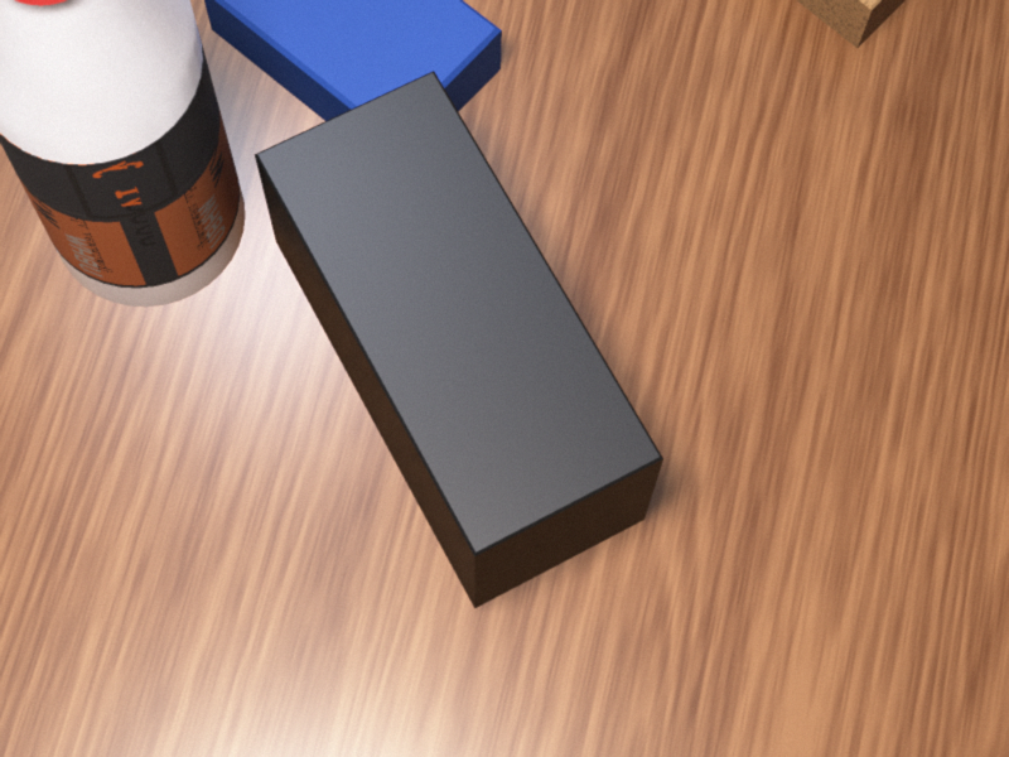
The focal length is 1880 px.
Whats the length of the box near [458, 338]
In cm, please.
14.1
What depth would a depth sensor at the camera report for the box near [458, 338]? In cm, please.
50.5
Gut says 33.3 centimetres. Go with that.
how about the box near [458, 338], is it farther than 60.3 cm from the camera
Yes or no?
no
